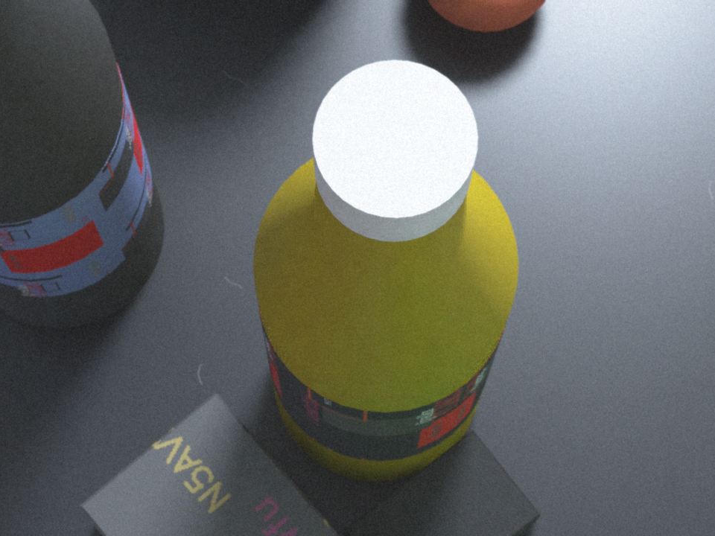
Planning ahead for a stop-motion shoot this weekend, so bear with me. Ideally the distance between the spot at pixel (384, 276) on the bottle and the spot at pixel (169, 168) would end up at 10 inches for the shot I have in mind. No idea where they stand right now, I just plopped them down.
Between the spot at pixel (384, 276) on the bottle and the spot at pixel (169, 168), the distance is 8.4 inches.
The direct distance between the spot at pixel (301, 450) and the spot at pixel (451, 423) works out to 3 inches.
